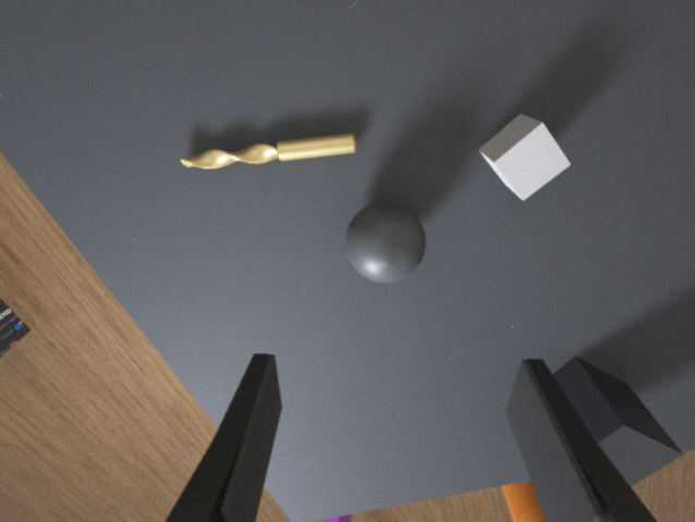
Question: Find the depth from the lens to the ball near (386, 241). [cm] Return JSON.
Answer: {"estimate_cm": 17.6}

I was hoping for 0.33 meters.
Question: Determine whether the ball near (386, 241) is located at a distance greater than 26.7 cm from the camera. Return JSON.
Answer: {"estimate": false}

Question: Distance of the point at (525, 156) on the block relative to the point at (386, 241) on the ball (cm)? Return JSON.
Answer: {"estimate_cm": 7.5}

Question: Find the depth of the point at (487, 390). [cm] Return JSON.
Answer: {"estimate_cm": 28.2}

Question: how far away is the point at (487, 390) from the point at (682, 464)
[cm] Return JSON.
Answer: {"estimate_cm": 219.7}

